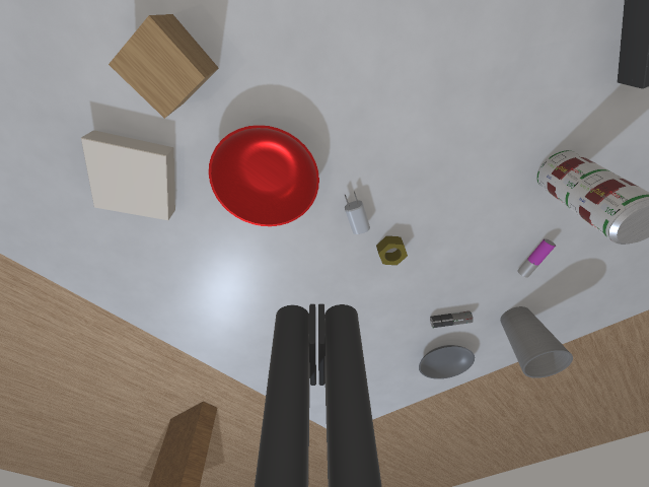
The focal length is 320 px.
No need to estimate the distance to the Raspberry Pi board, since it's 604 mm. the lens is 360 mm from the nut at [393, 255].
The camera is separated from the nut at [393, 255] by 360 mm.
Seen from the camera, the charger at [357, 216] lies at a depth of 315 mm.
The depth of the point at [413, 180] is 312 mm.
